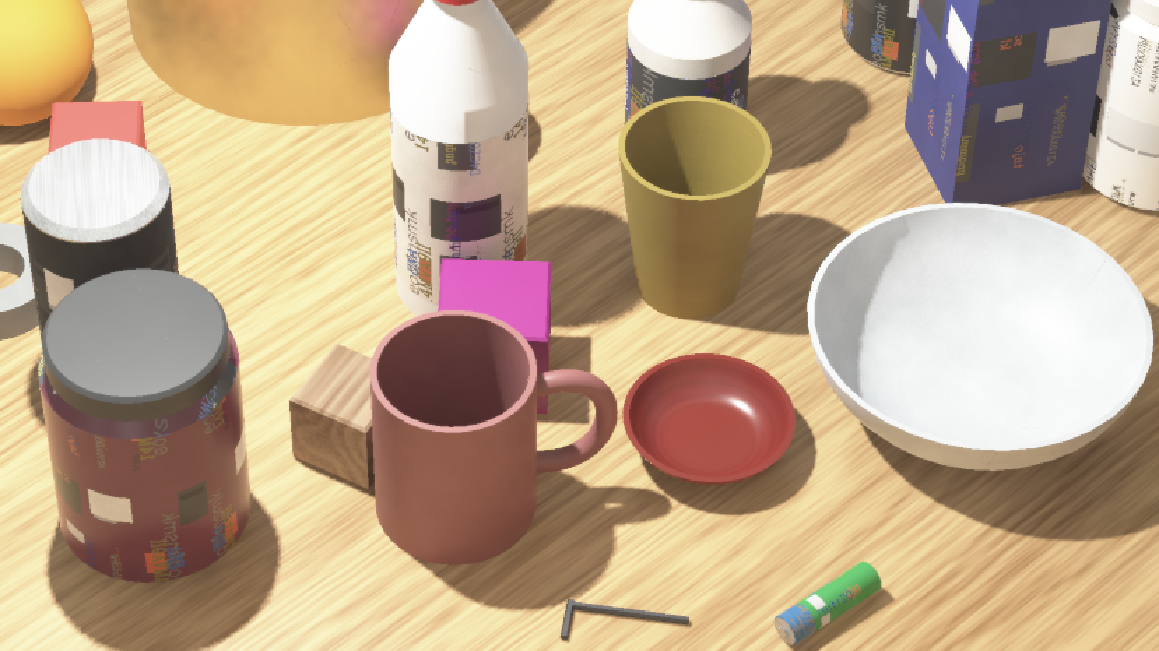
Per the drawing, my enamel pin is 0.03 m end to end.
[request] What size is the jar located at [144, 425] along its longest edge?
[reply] 0.14 m
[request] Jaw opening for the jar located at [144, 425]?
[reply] 0.08 m
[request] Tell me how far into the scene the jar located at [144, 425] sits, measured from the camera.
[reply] 1.28 m
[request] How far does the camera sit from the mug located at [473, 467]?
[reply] 1.31 m
